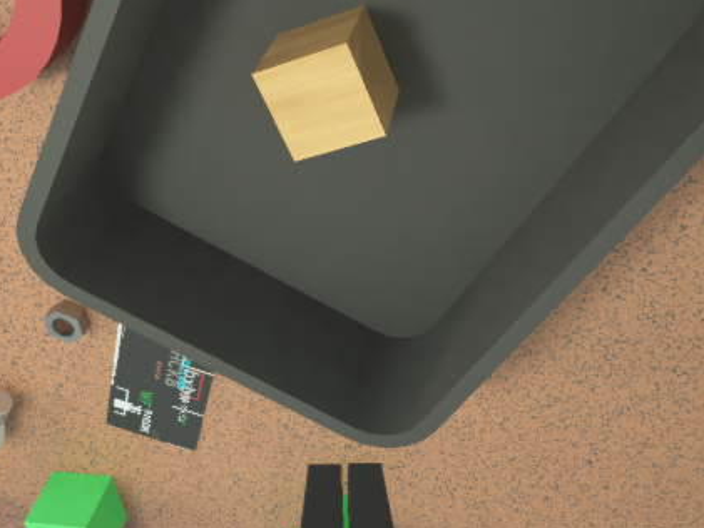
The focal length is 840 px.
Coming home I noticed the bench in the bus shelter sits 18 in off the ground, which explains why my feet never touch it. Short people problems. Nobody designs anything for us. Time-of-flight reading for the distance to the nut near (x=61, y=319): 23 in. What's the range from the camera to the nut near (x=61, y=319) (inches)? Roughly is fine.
23

